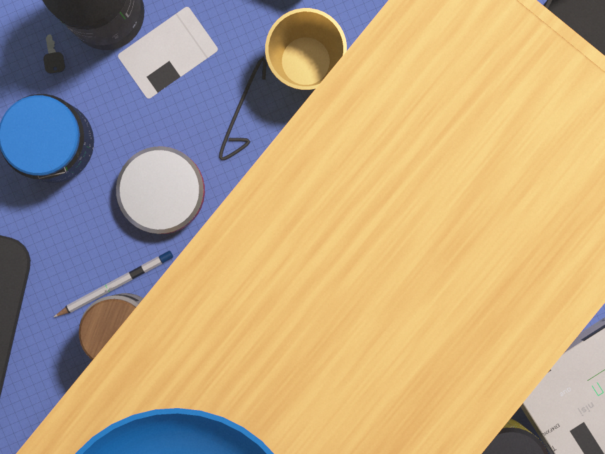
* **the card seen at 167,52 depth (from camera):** 1598 millimeters.
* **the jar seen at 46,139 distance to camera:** 1498 millimeters.
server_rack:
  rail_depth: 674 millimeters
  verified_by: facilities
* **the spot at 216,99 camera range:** 1598 millimeters.
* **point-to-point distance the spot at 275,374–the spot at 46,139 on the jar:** 646 millimeters.
